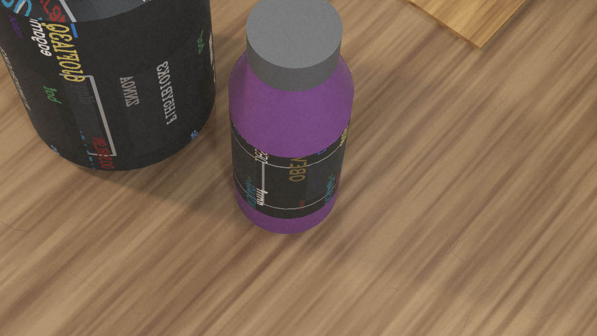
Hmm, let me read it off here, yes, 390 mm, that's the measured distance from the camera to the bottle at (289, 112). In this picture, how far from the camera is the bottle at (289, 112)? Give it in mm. 390 mm
